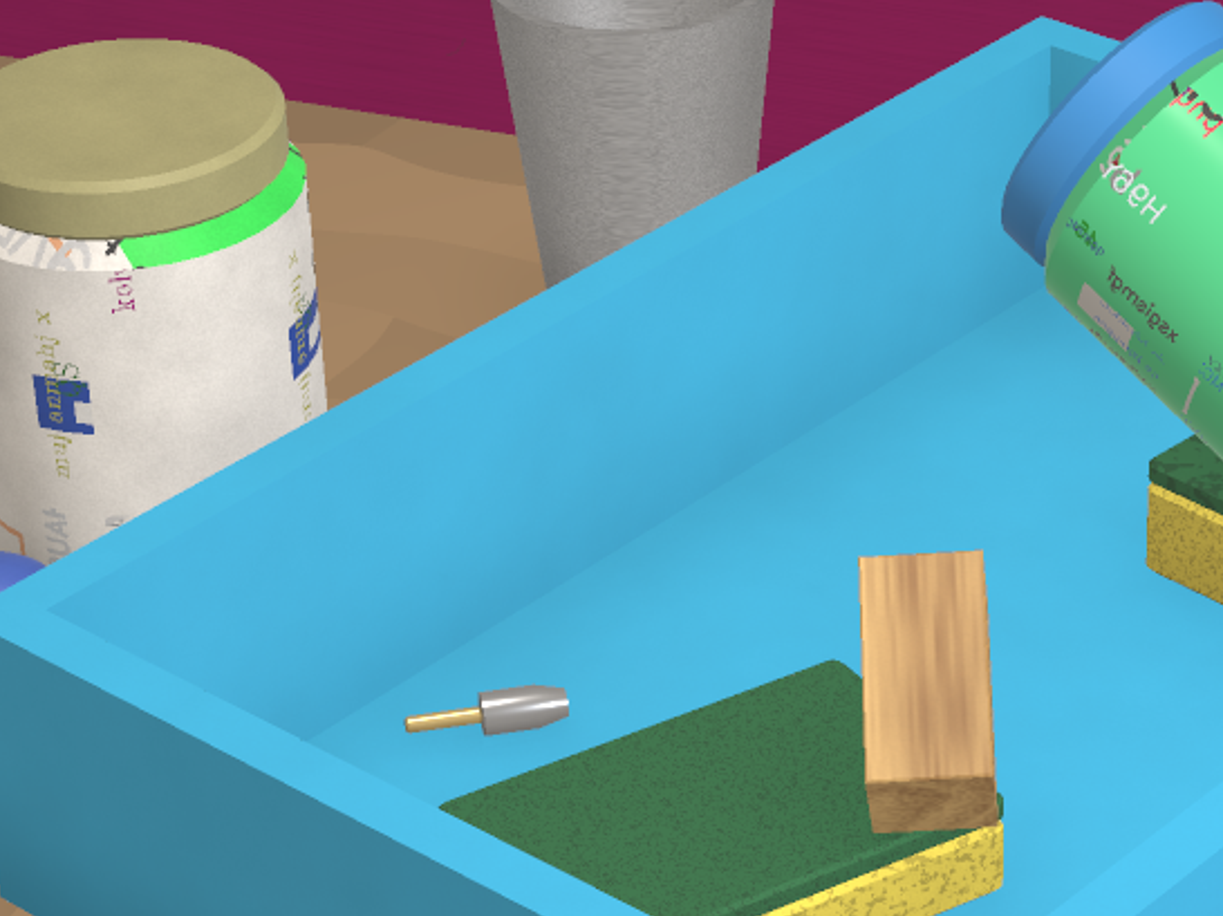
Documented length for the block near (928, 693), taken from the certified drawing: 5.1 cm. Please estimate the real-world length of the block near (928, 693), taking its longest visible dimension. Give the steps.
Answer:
Physical size = 5.1 cm (as stated)
No estimate is needed, so the answer is 5.1 cm.
